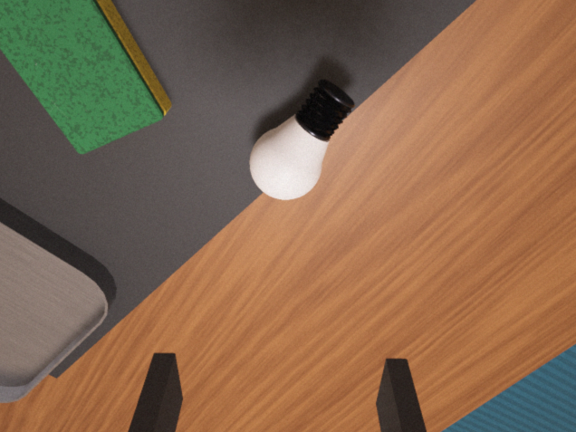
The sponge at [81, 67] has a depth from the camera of 10 in.
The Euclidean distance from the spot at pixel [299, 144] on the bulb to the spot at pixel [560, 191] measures 8 in.
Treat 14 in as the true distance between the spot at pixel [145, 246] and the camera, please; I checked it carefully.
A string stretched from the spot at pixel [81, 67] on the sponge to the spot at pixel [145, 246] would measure 6 in.
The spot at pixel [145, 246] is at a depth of 14 in.
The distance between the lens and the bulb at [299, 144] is 10 in.
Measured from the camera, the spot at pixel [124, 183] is 13 in away.
